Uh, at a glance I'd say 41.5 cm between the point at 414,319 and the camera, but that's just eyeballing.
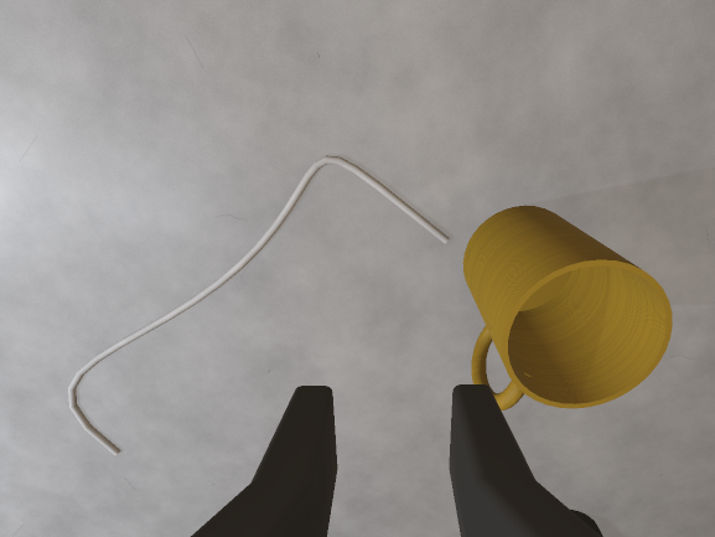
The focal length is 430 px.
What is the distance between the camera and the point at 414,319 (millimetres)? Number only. 328
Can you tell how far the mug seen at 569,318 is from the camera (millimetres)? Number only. 281
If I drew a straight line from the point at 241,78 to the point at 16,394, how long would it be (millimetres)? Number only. 316
